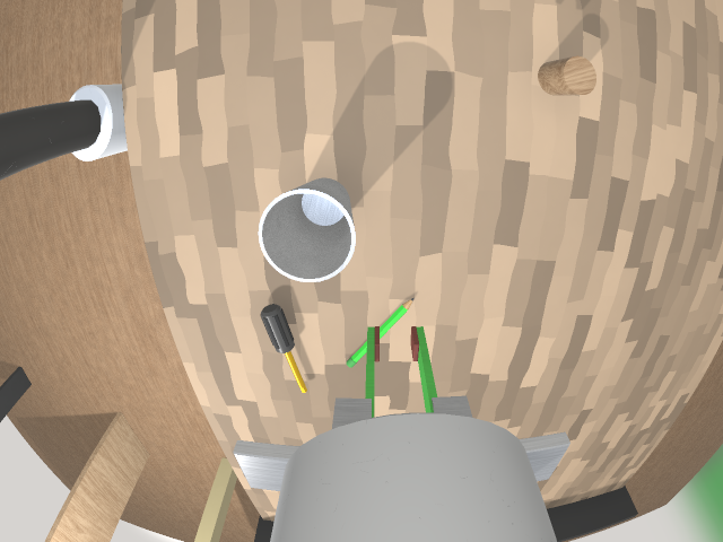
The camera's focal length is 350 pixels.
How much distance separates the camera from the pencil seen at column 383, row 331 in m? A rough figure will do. I'd estimate 0.39 m.
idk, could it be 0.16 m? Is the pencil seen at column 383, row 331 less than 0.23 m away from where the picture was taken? no
